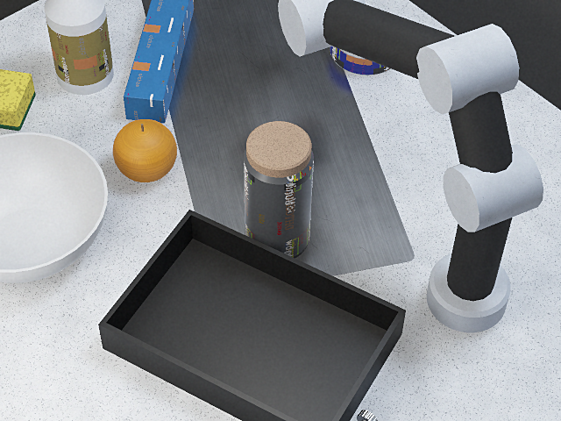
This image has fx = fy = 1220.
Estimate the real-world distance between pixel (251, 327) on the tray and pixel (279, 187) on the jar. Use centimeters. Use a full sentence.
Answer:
The 3D distance between pixel (251, 327) on the tray and pixel (279, 187) on the jar comes to 14.9 centimetres.
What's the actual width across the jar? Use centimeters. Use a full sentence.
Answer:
Width-wise, the jar comes in at 6.5 centimetres.
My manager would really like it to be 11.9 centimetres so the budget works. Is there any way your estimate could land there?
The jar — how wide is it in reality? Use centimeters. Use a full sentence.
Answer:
Measured across, the jar comes to 6.5 centimetres.
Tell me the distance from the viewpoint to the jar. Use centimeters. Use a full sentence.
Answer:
In camera coordinates, the jar has a depth of 115.9 centimetres.
